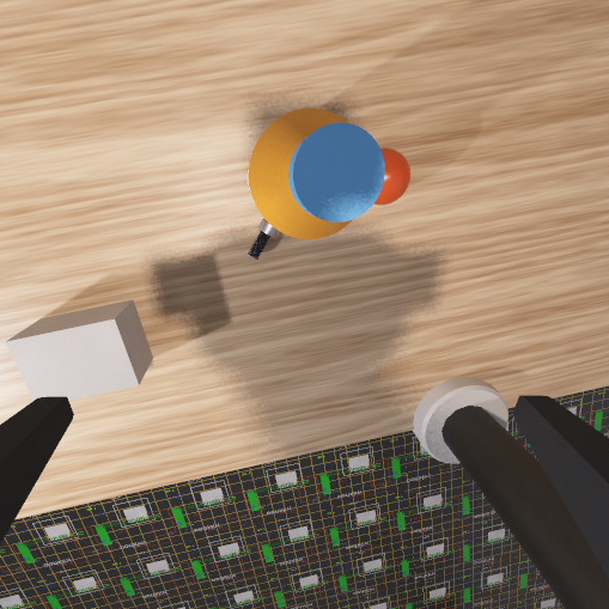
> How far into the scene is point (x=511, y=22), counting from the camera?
about 27.7 cm
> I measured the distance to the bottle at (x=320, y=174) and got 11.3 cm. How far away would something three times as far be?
33.9 cm
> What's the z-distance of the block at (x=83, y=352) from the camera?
about 24.5 cm
